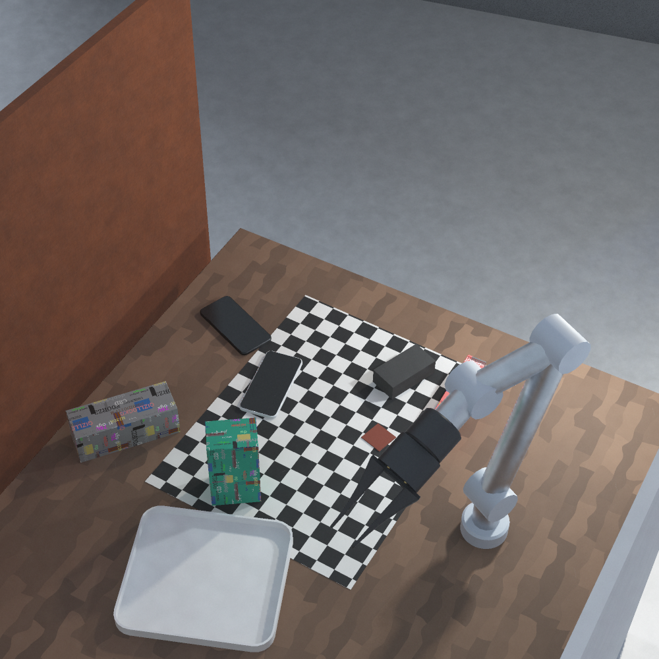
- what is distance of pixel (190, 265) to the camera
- 2.74 meters
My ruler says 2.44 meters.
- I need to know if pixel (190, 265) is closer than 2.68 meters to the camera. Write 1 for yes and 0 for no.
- 1
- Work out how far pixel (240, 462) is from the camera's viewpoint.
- 1.87 meters
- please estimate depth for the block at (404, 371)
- 2.1 meters
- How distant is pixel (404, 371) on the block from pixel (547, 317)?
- 0.47 meters
